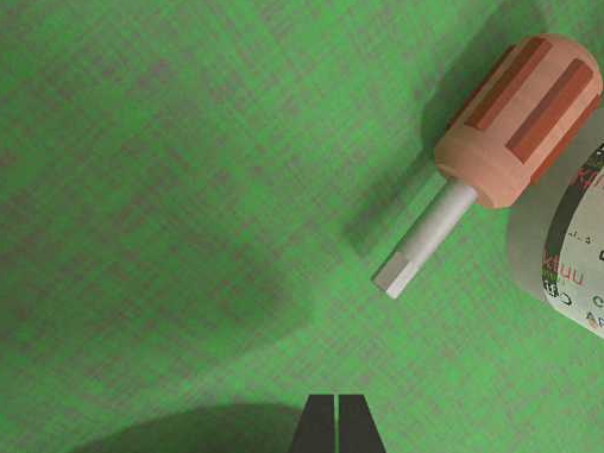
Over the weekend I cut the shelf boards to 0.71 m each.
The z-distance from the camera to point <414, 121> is 0.13 m.
